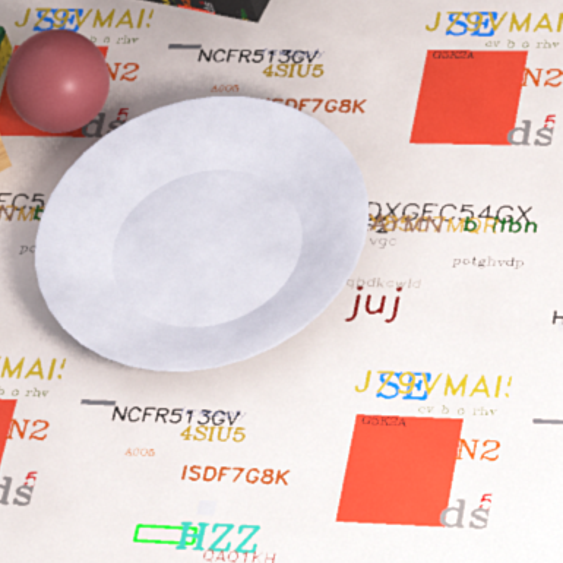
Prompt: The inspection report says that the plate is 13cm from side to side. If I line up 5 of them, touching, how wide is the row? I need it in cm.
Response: 65

